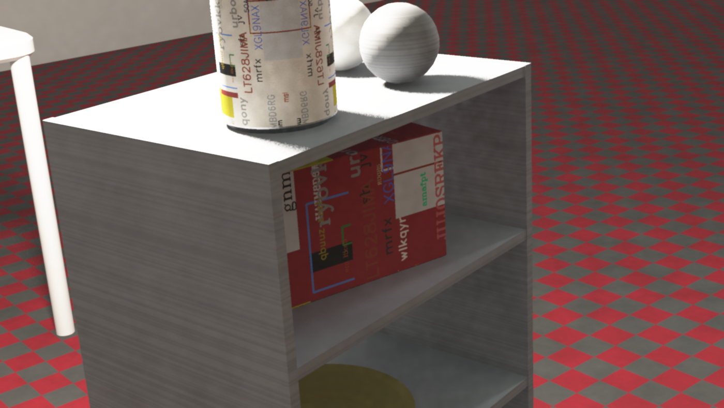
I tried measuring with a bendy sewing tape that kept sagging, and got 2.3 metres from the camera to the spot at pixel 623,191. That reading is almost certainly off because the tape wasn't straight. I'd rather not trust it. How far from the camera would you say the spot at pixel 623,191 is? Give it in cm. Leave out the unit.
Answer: 209.2
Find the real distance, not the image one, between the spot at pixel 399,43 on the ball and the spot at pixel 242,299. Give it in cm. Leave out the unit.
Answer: 21.1
